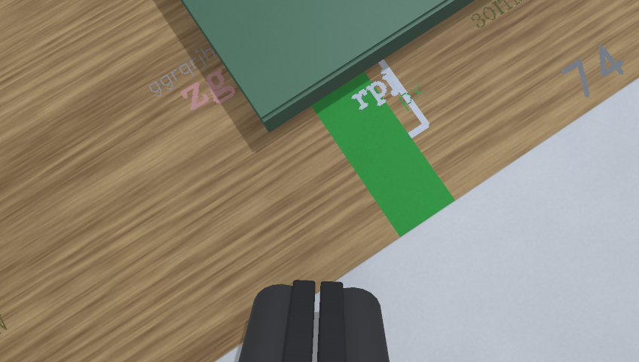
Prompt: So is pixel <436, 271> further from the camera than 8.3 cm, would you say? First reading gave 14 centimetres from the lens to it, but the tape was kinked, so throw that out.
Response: Yes

